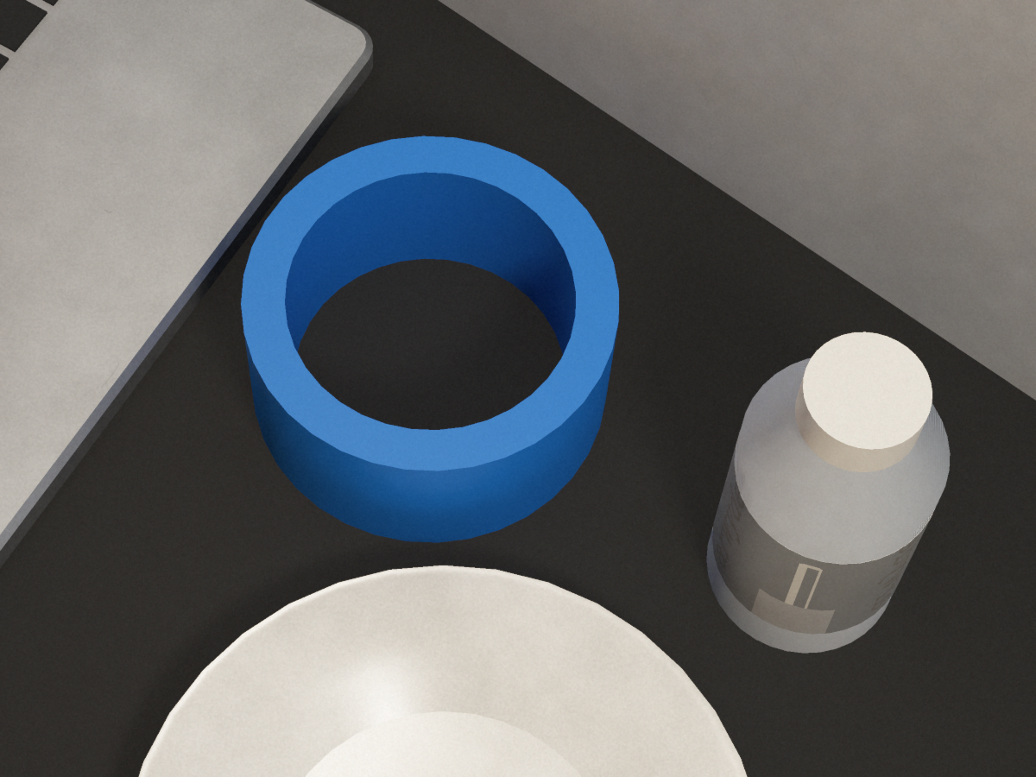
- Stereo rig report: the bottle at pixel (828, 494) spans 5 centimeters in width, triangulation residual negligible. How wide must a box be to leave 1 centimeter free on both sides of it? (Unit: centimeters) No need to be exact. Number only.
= 7
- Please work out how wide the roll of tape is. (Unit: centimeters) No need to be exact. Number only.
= 10
